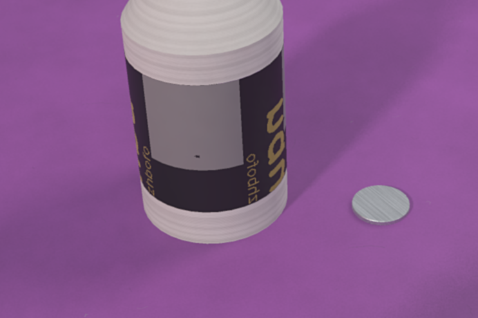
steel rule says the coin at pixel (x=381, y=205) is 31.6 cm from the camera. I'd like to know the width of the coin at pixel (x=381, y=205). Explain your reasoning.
Distance from the camera = 31.6 cm (from the question)
Edge pixels: (352, 205), (409, 205)
Size in pixels = 409 - 352 = 57 px
Focal length ~ 1060 px
Actual size = distance from the camera * size in pixels / focal length = 31.6 * 57 / 1060 = 1.7 cm
